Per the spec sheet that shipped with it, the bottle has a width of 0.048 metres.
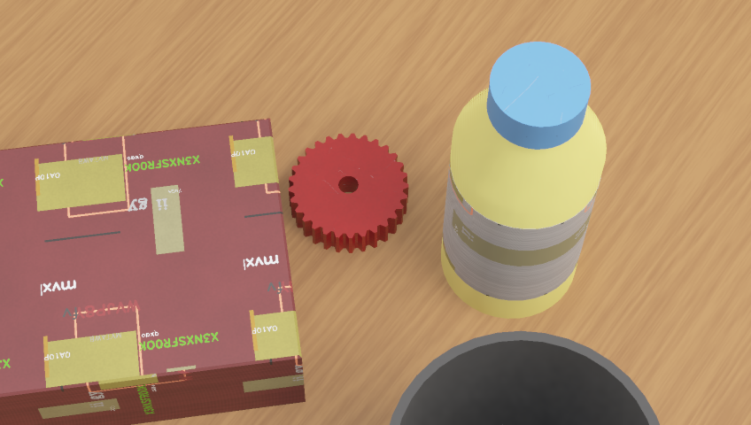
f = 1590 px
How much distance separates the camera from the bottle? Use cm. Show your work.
Real span ~ 4.8 cm (your figure)
Edges: (448, 171), (597, 188)
Span in pixels = sqrt((597 - 448)**2 + (188 - 171)**2) = 150 px
Depth = focal length * real span / span in pixels = 1590 * 4.8 / 150 = 50.9 cm
